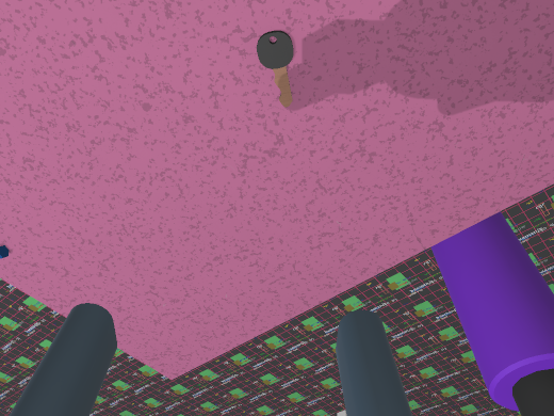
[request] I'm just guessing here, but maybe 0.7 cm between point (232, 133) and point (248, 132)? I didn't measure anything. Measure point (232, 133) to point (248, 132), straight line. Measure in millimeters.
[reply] 10mm
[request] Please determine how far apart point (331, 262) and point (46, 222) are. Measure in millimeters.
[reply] 207mm
